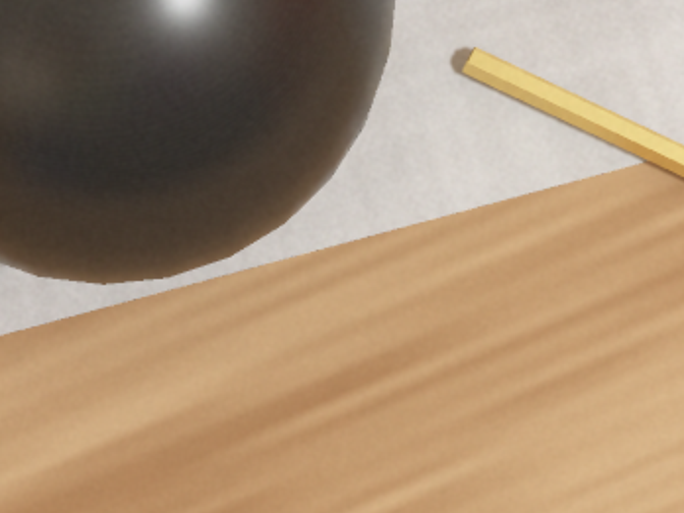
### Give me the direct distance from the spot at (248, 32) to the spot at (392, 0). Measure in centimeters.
The straight-line distance between the spot at (248, 32) and the spot at (392, 0) is 2.8 cm.

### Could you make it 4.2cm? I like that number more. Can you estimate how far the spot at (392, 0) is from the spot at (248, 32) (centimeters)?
The 3D distance between the spot at (248, 32) and the spot at (392, 0) comes to 2.8 cm.

